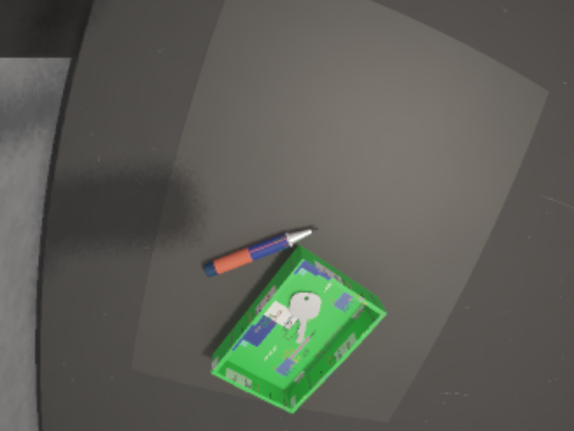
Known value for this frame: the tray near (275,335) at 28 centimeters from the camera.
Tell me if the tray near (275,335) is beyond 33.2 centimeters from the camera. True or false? false
